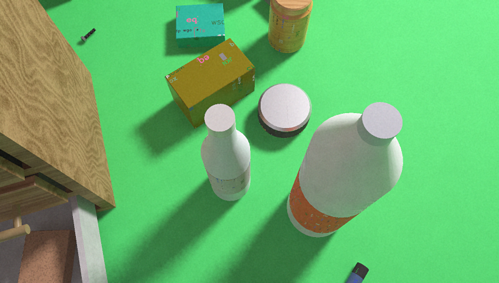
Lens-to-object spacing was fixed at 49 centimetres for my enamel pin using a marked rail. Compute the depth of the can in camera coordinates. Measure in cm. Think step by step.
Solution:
Physical size ≈ 8.3 cm
Edges: (258, 110), (311, 110)
Apparent size = 311 − 258 = 53 px
Focal length ≈ 380 px
Depth = focal length × physical size / apparent size = 380 × 8.3 / 53 = 59.5 cm
